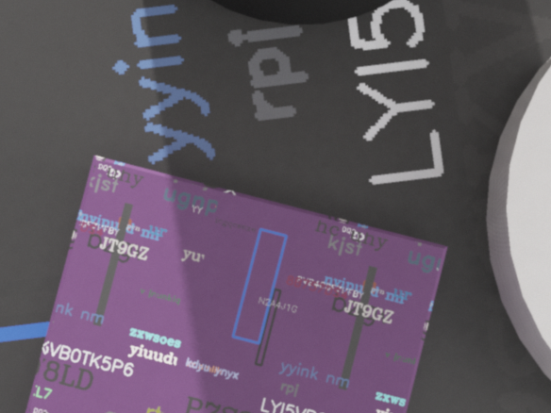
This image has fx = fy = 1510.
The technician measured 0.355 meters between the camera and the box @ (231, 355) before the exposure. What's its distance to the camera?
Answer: 0.355 meters
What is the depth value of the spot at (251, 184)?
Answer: about 0.39 meters
